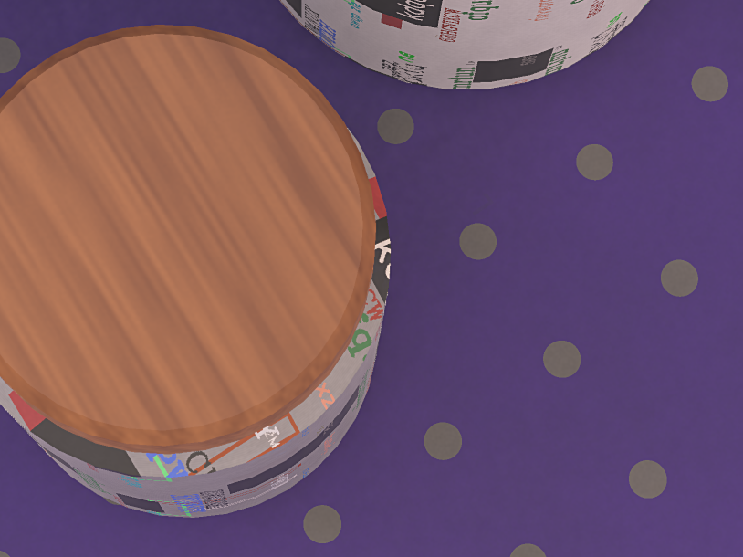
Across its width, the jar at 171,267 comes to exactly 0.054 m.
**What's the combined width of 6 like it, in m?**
0.324 m

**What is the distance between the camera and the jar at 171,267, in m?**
0.283 m

